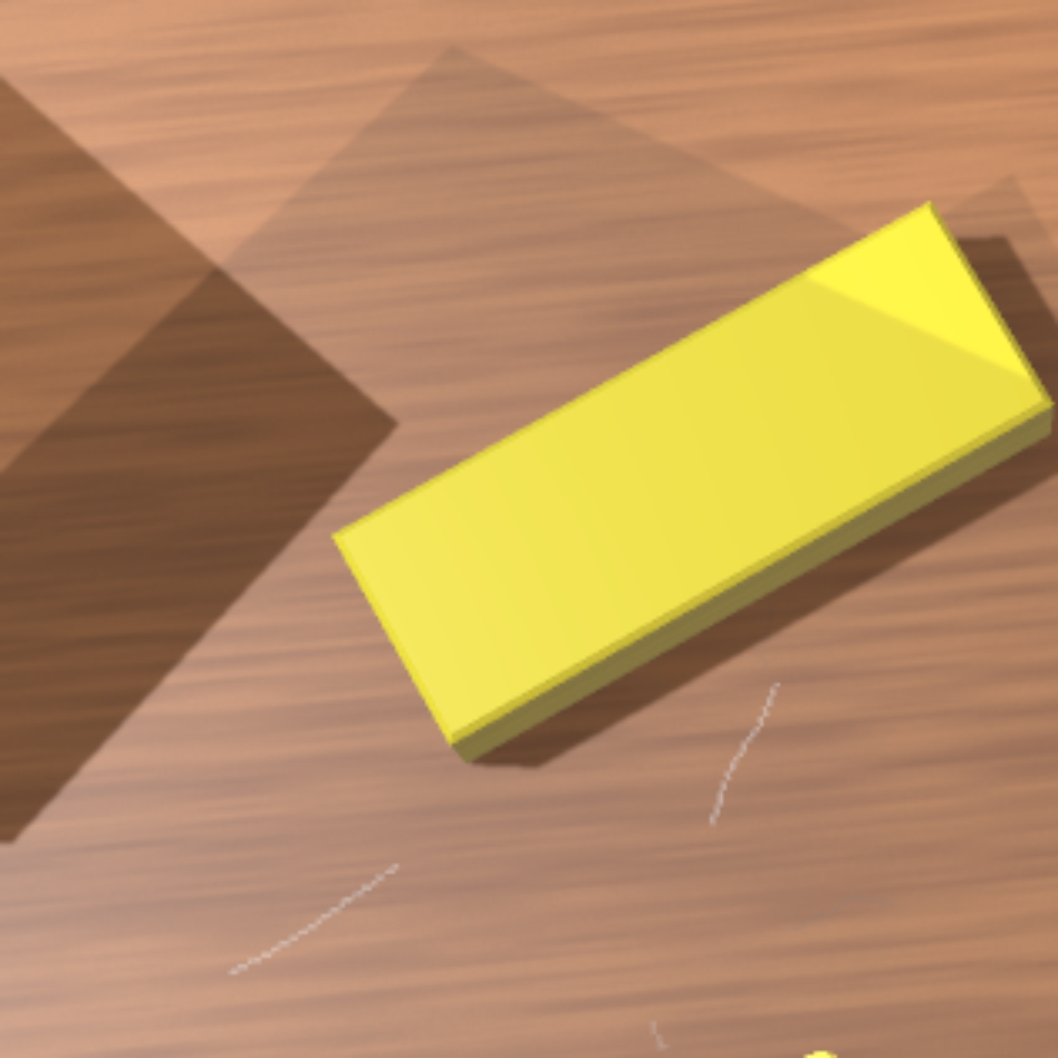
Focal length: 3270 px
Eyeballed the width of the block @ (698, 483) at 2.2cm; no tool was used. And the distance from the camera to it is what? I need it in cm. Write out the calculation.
Real size: about 3.2 cm
Edges: (633, 365), (763, 595)
Apparent size = sqrt((763 - 633)^2 + (595 - 365)^2) = 264 px
Distance = focal length * real size / apparent size = 3270 * 3.2 / 264 = 39.6 cm
